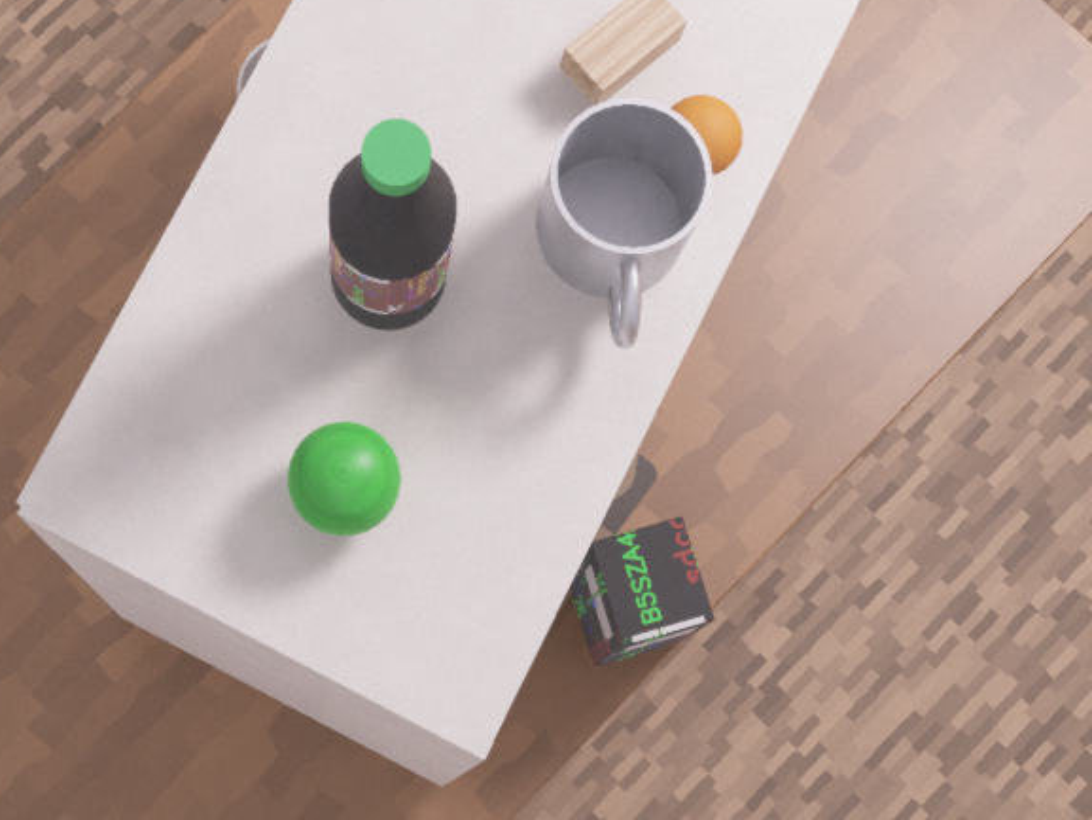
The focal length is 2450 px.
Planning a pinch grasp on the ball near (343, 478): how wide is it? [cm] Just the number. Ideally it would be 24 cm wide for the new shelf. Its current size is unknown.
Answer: 5
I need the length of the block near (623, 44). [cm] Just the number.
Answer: 6
